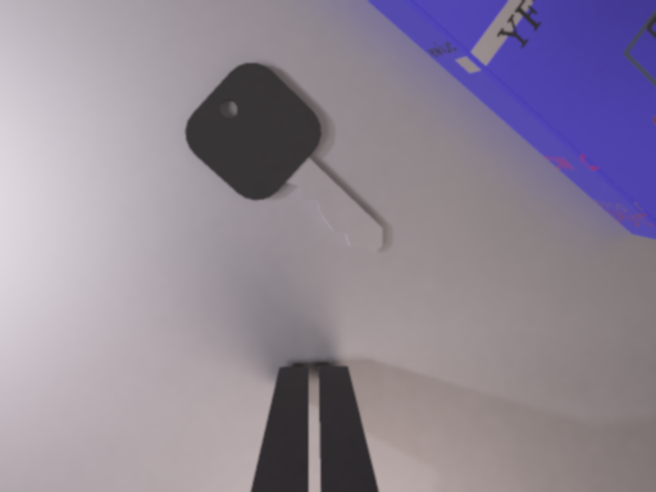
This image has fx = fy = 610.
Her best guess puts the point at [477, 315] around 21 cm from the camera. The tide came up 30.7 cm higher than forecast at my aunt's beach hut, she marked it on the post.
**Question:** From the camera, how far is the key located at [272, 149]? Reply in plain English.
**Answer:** 13.9 cm.

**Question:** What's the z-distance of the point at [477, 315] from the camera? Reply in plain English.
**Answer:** 16 cm or so.

